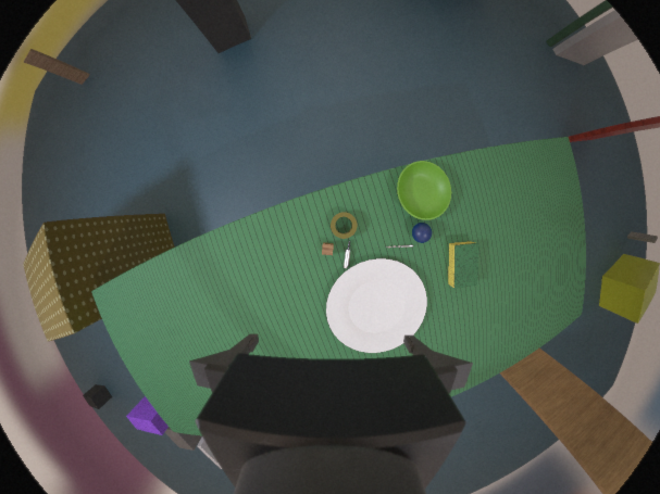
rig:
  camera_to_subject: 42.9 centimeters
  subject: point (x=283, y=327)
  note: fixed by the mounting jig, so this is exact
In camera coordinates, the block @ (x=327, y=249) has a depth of 38.8 centimeters.
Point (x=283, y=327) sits 42.9 centimeters from the camera.
